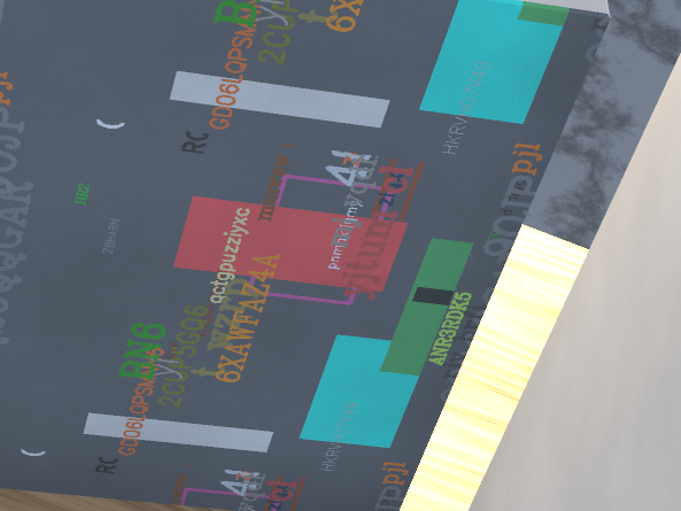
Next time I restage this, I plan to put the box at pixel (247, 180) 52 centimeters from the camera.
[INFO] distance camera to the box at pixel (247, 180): 62.2 centimeters
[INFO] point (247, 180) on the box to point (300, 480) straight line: 13.1 centimeters
